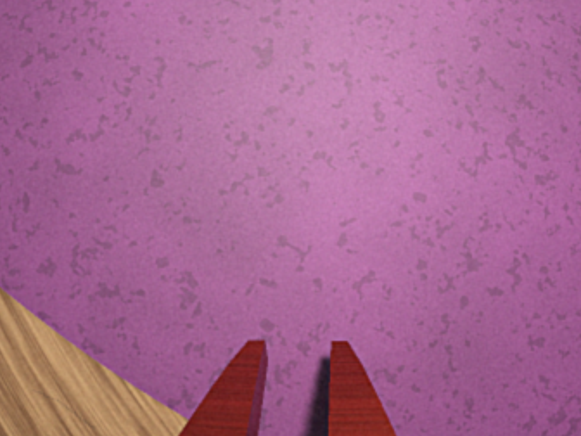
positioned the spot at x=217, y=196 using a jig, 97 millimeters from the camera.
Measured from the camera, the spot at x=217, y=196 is 97 millimeters away.
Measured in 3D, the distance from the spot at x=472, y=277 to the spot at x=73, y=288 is 78 millimeters.
